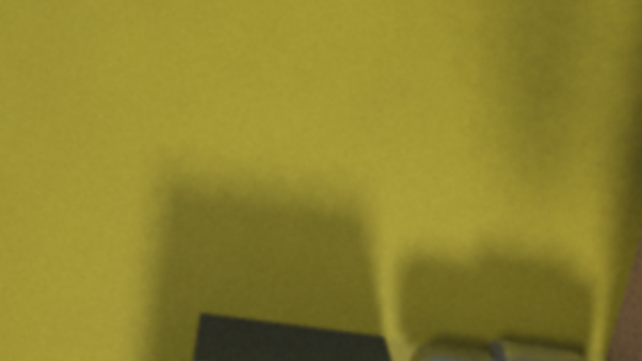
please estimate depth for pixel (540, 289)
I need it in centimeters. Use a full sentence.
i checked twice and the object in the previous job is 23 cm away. Relative to the camera, pixel (540, 289) sits at a depth of 14 cm.
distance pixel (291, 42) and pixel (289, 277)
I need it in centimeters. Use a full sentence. In the real scene, pixel (291, 42) and pixel (289, 277) are separated by 4 cm, point to point.
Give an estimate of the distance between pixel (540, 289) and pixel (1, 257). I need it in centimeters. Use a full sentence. As the crow flies, pixel (540, 289) to pixel (1, 257) is 9 cm.
